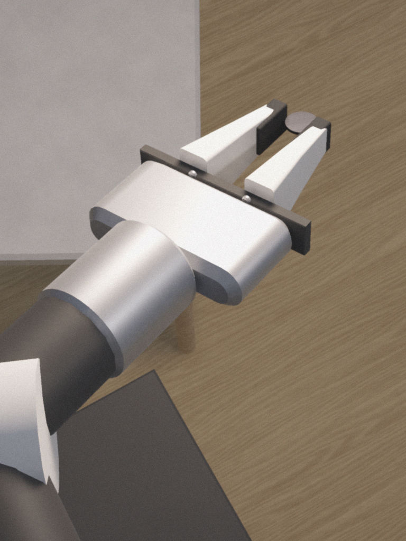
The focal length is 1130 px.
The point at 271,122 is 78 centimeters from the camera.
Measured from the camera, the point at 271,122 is 78 centimeters away.
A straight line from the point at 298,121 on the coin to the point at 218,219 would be 12.7 centimeters long.
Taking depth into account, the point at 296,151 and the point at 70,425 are 45.2 centimeters apart.
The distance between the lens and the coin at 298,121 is 79.1 centimeters.
